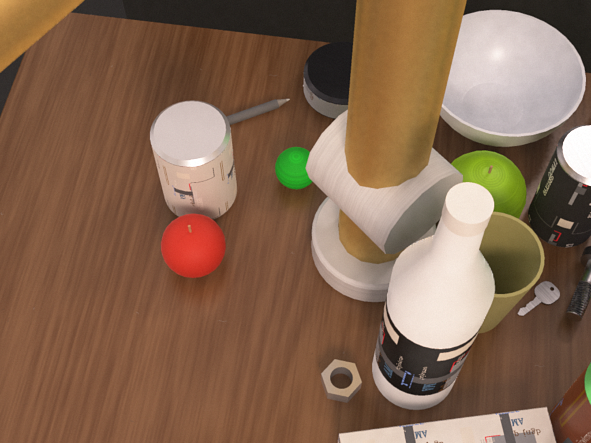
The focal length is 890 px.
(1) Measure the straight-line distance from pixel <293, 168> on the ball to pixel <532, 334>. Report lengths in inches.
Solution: 11
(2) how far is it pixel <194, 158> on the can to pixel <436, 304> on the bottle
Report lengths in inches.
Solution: 11.1
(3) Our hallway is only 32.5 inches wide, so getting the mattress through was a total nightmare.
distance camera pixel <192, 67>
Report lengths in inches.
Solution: 38.8
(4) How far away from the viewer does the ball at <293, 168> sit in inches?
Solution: 34.4
